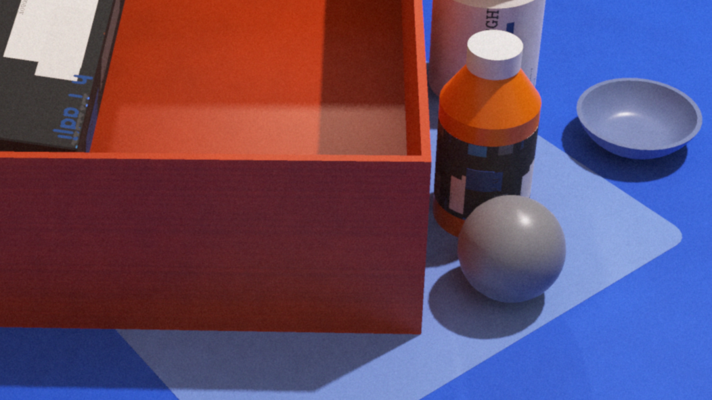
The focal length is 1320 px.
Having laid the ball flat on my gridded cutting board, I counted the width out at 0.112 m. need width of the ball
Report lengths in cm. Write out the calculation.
True size ≈ 11.2 cm (as stated)
There's nothing to calculate: the width is 11.2 cm.
